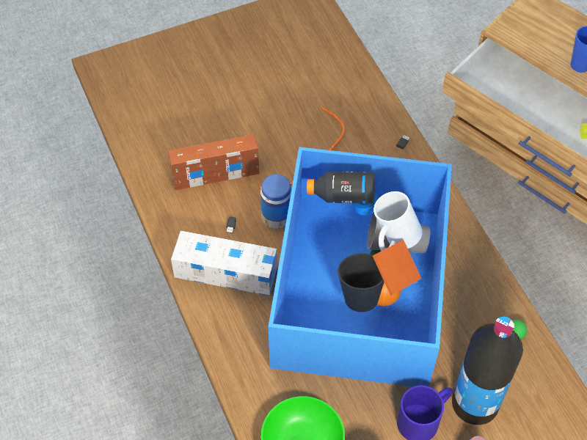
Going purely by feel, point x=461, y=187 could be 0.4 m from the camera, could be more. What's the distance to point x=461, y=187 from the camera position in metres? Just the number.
3
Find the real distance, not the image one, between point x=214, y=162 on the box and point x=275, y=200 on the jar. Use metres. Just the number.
0.2
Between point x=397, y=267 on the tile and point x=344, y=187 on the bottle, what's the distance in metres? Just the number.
0.2
